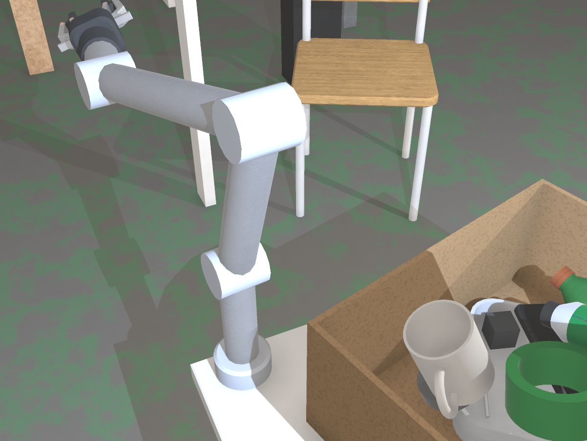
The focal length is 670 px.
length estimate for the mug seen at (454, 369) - 11.6 centimeters
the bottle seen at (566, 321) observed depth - 70.8 centimeters
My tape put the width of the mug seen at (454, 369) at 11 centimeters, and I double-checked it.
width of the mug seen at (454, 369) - 11 centimeters
